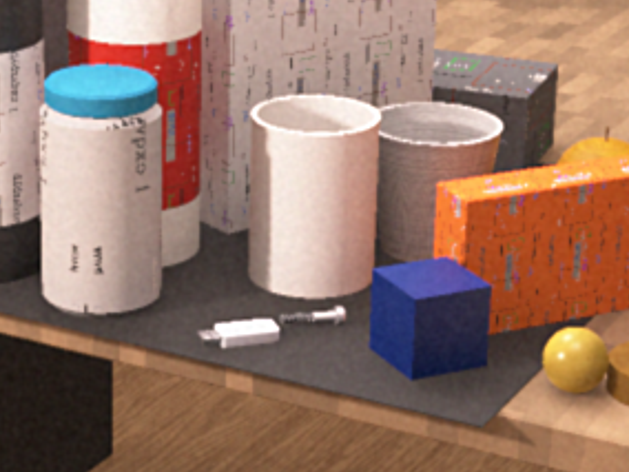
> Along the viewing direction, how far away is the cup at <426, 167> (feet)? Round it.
5
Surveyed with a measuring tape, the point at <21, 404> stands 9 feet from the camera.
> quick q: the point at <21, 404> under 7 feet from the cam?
no
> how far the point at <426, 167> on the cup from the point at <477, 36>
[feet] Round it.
2
